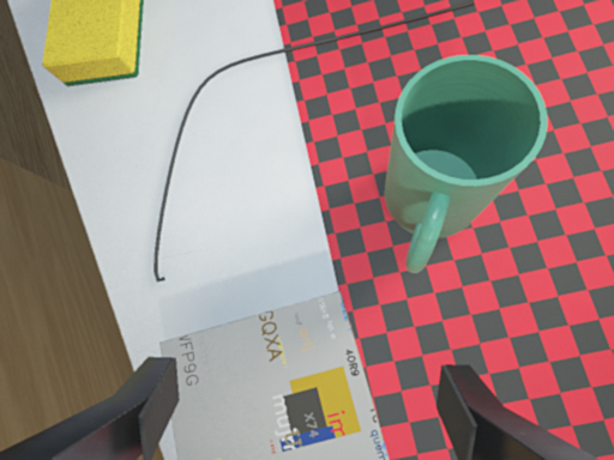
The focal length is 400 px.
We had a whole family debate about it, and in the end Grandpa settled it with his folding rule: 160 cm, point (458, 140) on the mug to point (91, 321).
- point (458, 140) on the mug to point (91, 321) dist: 160 cm
